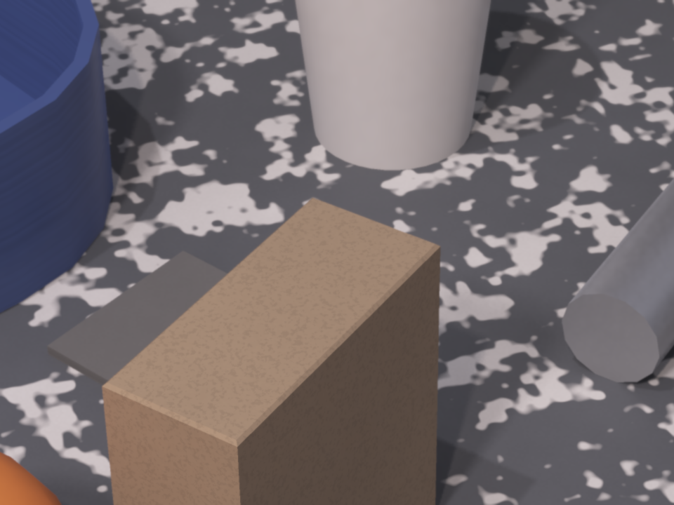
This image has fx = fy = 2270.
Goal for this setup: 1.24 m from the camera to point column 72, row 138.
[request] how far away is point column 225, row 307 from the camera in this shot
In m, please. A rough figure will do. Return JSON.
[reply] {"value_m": 0.47}
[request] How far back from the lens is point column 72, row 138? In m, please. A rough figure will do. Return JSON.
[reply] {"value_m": 0.6}
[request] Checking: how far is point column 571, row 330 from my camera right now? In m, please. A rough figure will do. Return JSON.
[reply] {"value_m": 0.57}
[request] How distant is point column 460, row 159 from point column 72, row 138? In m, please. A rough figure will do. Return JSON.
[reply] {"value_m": 0.12}
